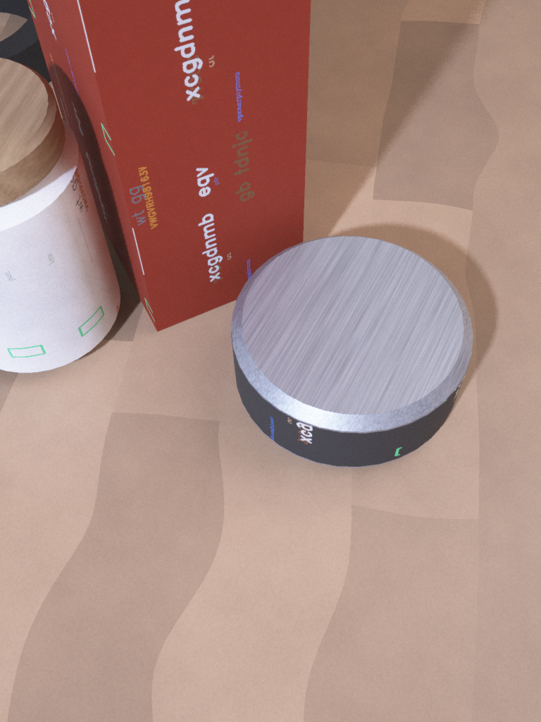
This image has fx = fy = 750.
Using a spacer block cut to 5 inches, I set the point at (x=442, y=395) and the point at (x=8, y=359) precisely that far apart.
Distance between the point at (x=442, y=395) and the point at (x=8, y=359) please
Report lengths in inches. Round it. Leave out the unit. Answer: 5
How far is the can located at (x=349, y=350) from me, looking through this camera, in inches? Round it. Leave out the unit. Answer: 8
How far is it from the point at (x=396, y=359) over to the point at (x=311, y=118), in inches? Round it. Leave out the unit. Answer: 5
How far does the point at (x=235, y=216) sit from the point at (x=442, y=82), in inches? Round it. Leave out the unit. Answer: 6
